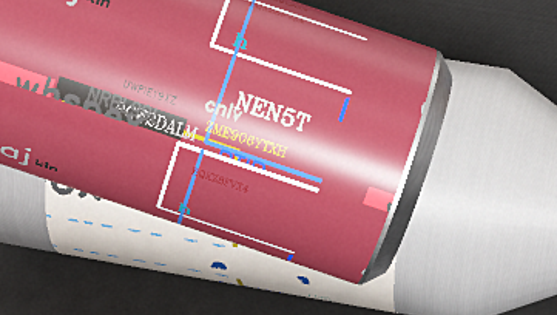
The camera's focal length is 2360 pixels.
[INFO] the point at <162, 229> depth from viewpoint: 54.8 cm.
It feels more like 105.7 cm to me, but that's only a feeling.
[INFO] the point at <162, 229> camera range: 54.8 cm.
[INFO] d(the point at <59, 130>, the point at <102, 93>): 1.3 cm.
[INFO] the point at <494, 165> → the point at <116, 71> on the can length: 9.9 cm.
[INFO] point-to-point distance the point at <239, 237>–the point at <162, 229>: 5.6 cm.
